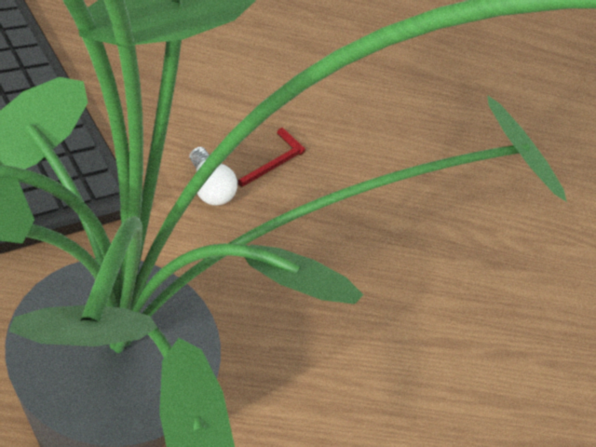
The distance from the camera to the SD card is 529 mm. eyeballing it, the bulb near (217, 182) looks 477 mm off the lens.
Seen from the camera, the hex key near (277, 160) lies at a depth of 517 mm.
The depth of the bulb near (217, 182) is 465 mm.
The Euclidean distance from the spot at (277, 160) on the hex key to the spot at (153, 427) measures 252 mm.
